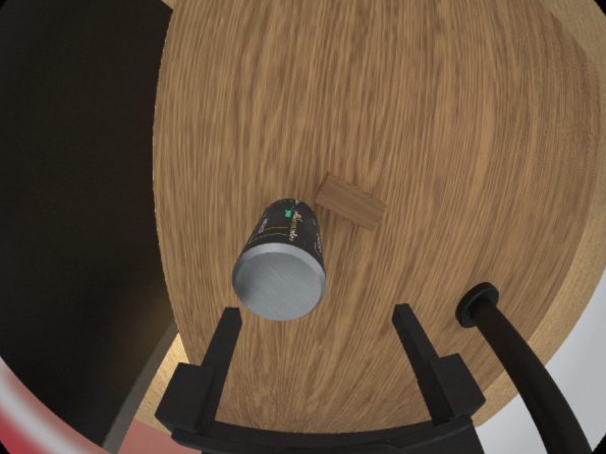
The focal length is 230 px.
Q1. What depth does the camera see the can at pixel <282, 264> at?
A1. approximately 14.2 centimeters

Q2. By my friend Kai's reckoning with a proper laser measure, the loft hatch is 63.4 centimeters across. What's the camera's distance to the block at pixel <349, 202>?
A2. approximately 22.7 centimeters

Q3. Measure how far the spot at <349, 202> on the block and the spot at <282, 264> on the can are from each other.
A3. approximately 11.5 centimeters

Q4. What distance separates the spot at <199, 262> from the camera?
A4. approximately 28.4 centimeters

